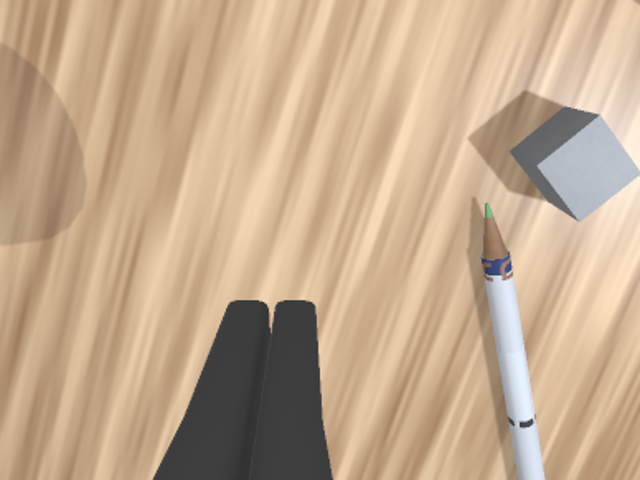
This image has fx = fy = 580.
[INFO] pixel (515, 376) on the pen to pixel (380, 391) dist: 0.048 m
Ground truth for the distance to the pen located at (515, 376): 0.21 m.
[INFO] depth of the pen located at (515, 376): 0.21 m
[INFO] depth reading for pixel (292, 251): 0.201 m
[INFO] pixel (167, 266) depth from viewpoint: 0.201 m
